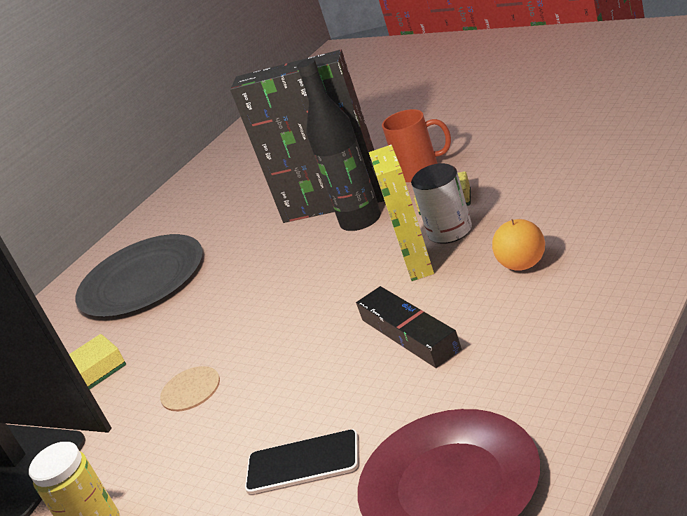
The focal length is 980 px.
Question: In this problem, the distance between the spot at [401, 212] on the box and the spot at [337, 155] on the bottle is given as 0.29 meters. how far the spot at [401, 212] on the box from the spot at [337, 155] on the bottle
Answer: I get 0.29 meters.

